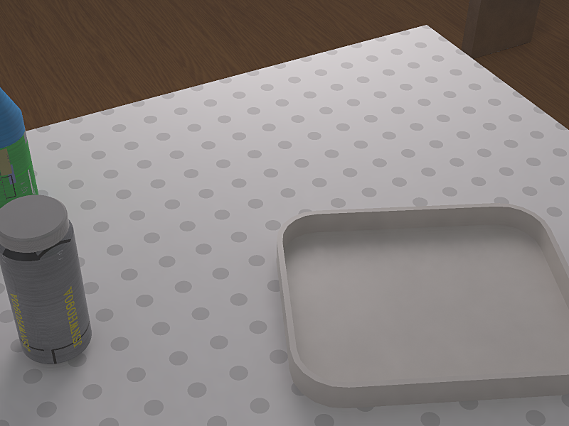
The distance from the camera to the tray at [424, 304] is 0.84 m.
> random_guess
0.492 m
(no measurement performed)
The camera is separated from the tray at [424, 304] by 0.84 m.
